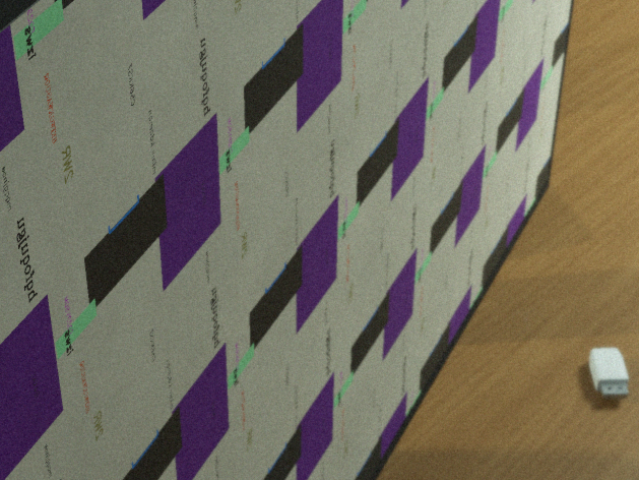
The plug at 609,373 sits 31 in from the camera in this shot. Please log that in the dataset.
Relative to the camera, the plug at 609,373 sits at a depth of 31 in.
